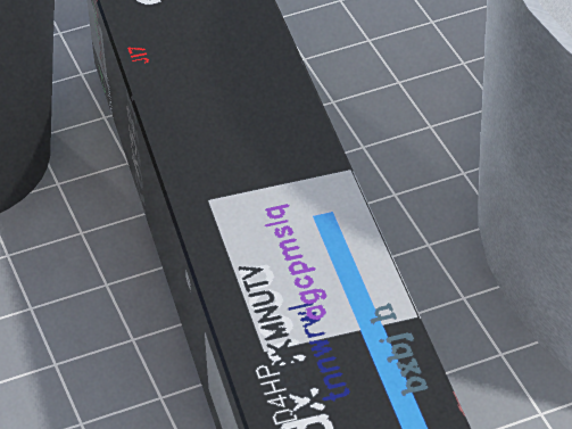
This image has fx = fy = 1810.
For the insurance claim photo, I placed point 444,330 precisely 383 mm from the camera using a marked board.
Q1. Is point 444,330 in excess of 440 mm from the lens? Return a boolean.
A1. False

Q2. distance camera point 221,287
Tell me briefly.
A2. 348 mm from the camera.

